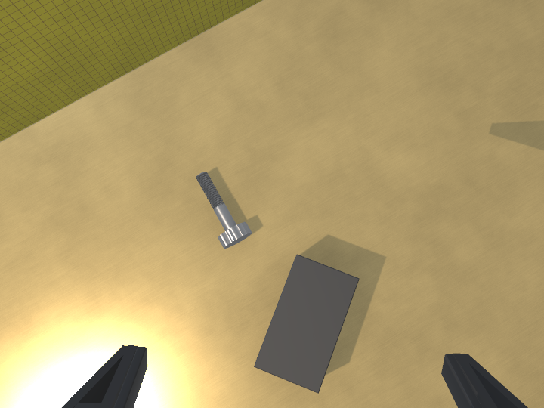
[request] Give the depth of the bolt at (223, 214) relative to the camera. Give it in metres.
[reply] It's roughly 0.439 m from the lens.
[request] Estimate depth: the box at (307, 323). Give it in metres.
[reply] It's about 0.39 m away.
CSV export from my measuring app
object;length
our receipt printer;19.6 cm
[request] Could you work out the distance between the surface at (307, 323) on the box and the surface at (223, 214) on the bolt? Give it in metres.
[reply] 0.122 m
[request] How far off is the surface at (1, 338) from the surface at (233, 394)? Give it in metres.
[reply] Around 0.214 m.
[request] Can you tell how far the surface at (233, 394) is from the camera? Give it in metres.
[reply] 0.432 m, roughly.
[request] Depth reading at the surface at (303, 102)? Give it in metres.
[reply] 0.477 m from the camera.
